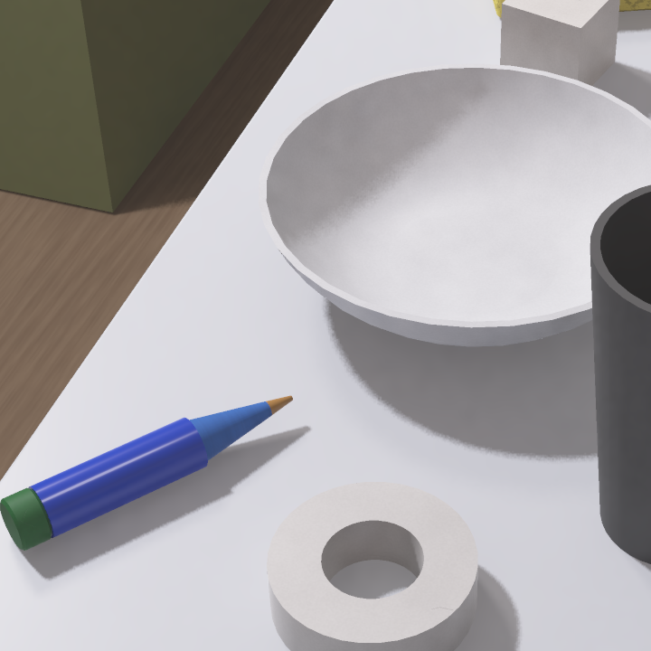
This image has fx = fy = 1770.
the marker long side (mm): 107
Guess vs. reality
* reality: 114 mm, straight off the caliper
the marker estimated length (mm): 114
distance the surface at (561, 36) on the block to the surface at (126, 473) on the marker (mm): 305
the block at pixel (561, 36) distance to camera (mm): 801
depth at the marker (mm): 620
